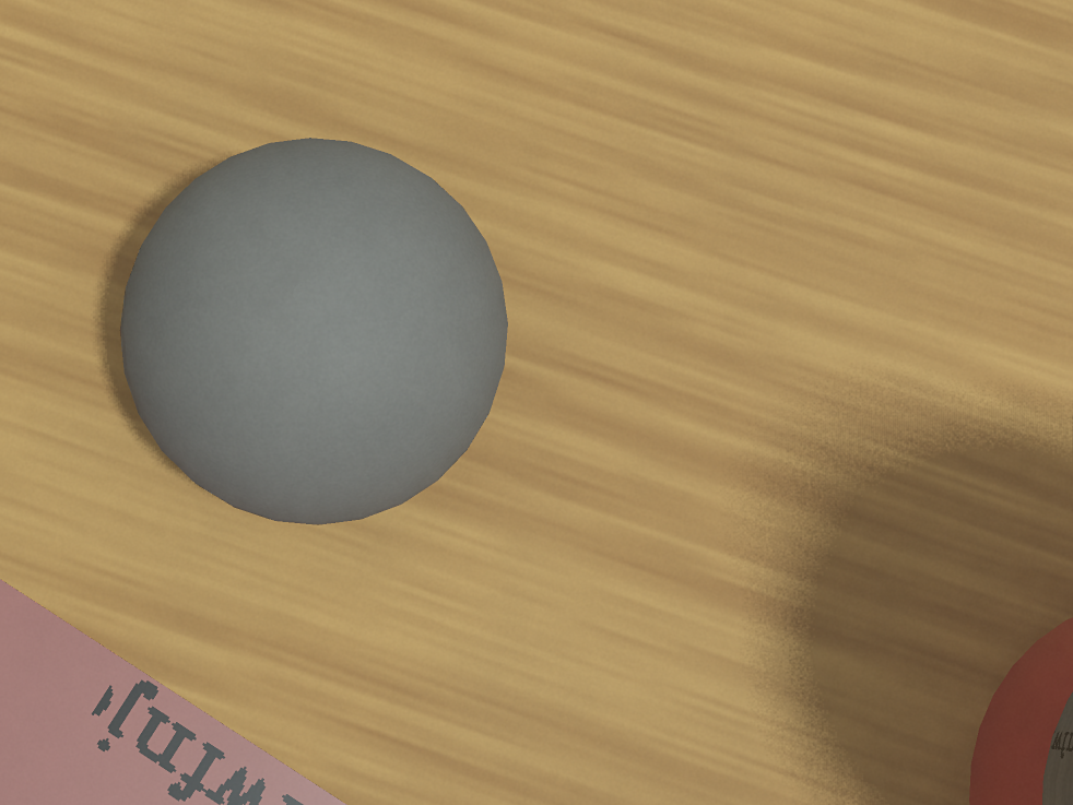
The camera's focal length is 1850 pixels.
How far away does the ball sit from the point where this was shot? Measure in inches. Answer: approximately 11.3 in
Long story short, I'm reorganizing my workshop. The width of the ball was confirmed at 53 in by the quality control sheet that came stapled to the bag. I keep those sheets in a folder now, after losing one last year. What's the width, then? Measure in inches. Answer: That 53 in doesn't fit this picture. I'd estimate 2.5 in.
